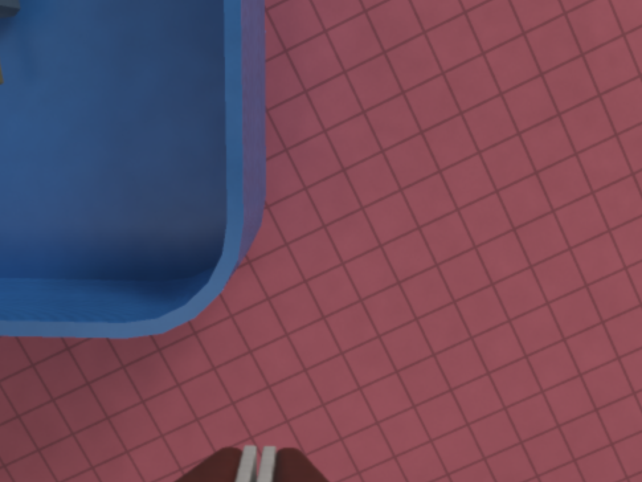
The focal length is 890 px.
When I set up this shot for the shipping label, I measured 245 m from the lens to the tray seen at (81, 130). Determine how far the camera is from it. I think there's been a mix-up: it looks like 245 mm, not 245 m.
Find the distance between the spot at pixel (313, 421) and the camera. 261 mm.
